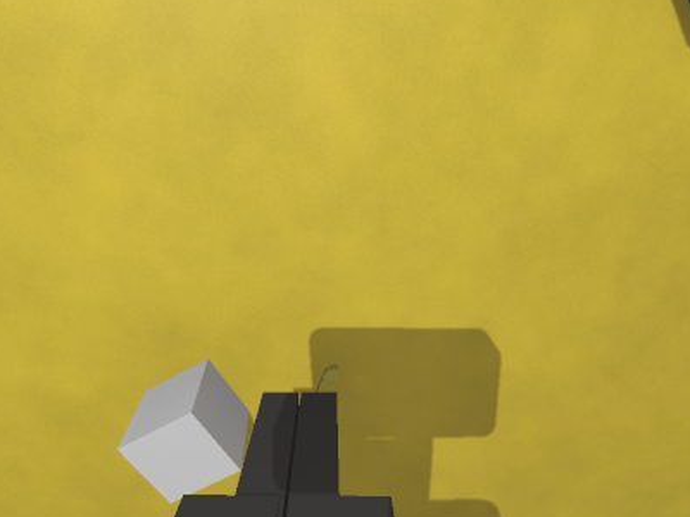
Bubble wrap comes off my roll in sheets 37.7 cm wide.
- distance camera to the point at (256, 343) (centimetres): 17.1
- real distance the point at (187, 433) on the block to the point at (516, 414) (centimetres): 13.9
